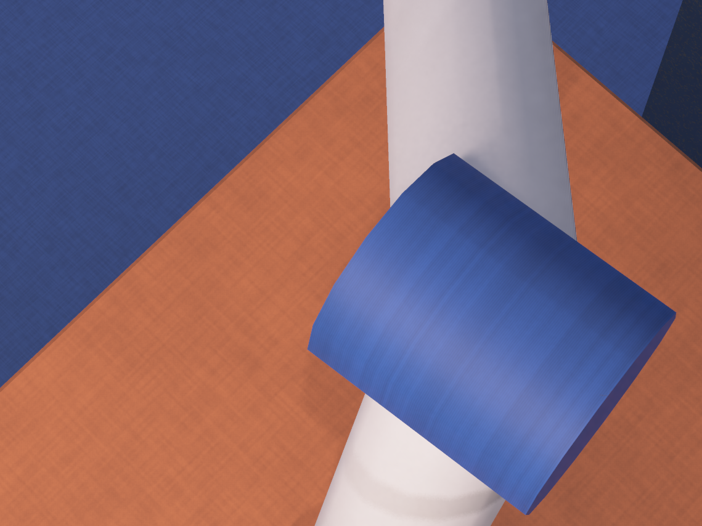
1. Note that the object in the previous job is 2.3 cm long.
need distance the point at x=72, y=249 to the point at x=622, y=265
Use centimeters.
~74.8 cm
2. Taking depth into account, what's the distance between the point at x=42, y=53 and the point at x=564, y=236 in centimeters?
~109.9 cm
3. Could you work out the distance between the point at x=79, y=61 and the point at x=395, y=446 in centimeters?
~106.7 cm
